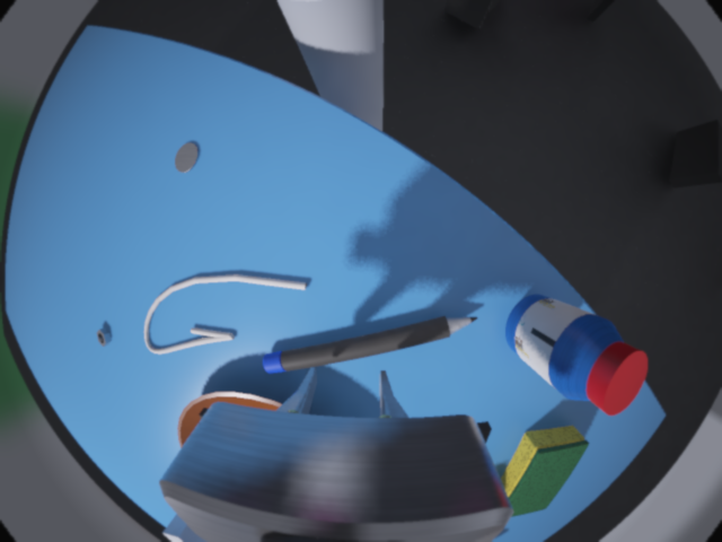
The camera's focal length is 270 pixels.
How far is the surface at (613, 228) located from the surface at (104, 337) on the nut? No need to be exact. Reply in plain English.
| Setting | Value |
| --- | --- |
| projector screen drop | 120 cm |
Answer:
The direct distance between the surface at (104, 337) on the nut and the surface at (613, 228) works out to 166 cm.
